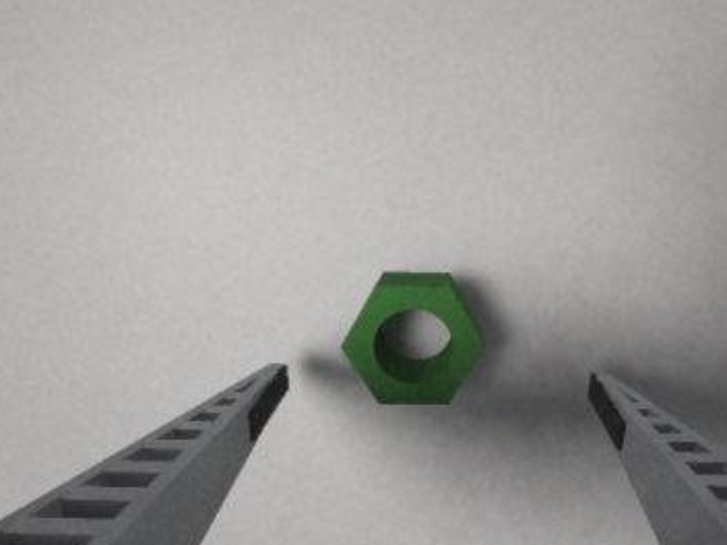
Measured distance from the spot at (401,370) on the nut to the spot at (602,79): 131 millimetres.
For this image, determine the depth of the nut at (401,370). 189 millimetres
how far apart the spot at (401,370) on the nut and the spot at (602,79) 131 millimetres
